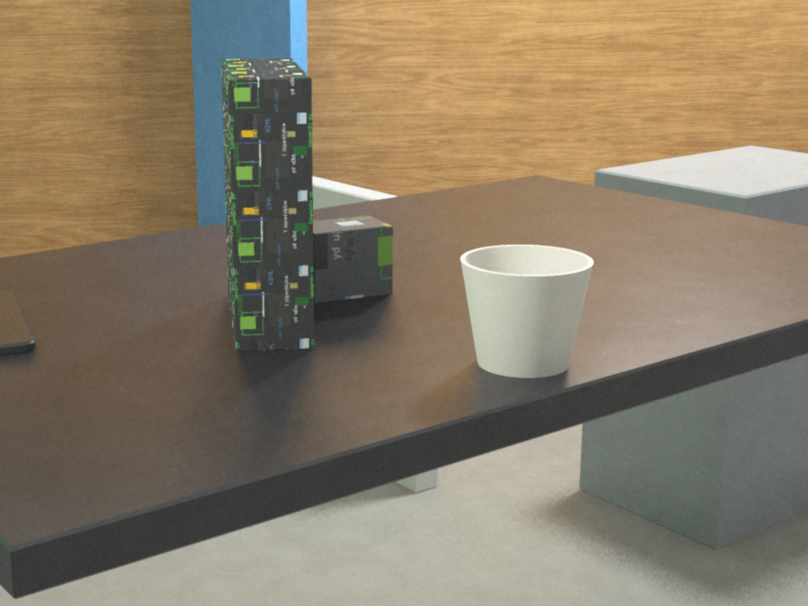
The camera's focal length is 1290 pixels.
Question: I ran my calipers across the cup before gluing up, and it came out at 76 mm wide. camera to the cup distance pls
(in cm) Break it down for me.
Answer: True size = 7.6 cm (your figure)
Edges: (470, 311), (581, 311)
Size in the image = 581 - 470 = 111 px
Distance from the camera = focal length * true size / size in the image = 1290 * 7.6 / 111 = 88.3 cm
